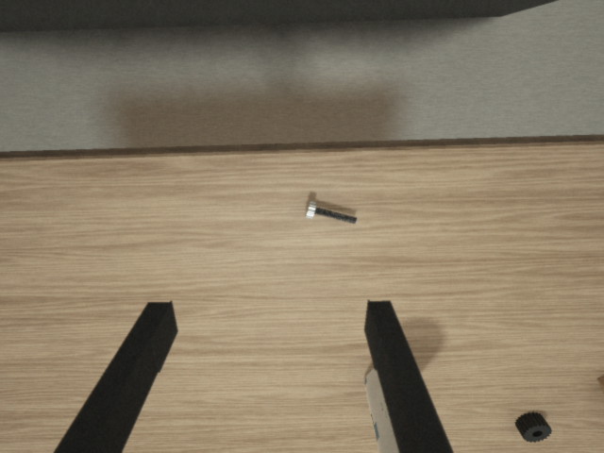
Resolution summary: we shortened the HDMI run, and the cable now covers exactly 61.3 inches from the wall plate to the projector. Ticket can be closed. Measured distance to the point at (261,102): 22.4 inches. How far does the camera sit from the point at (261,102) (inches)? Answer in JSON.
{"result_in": 22.4}
